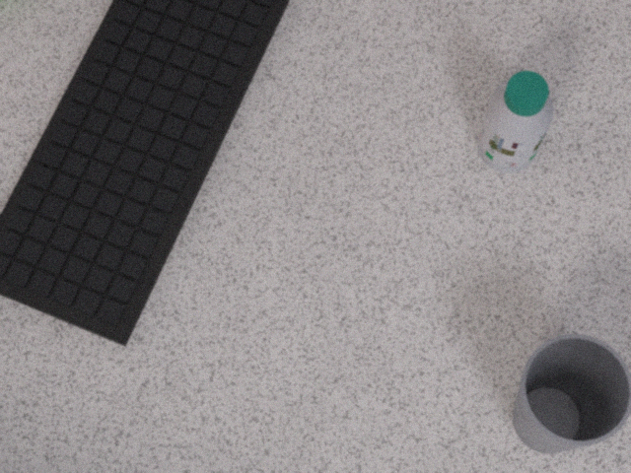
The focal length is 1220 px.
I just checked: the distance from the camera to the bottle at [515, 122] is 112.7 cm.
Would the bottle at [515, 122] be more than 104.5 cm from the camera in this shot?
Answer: yes
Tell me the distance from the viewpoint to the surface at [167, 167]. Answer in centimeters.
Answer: 120.9
